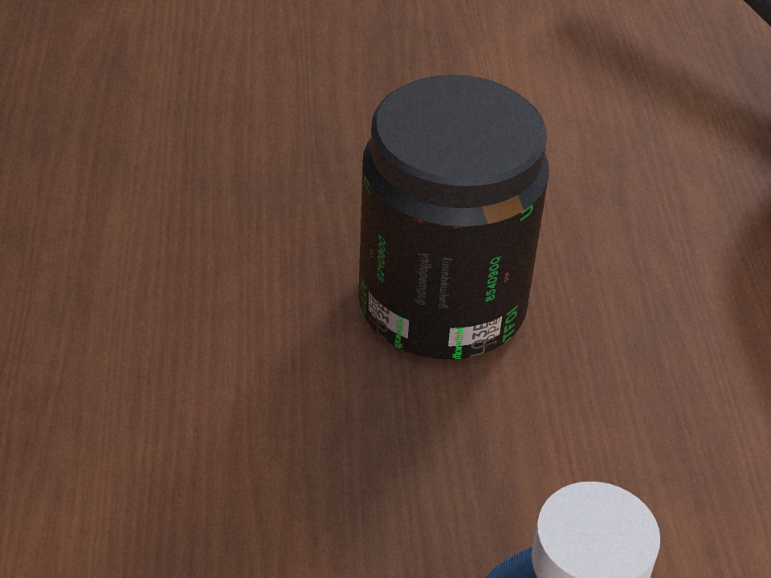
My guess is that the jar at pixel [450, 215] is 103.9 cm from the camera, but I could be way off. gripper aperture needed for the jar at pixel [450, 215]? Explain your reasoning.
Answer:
Depth ≈ 54.5 cm
Edge pixels: (362, 202), (538, 231)
Size in the image = √((538 - 362)² + (231 - 202)²) = 178 px
Focal length ≈ 1340 px
Real size = depth × size in the image / focal length = 54.5 × 178 / 1340 = 7.2 cm
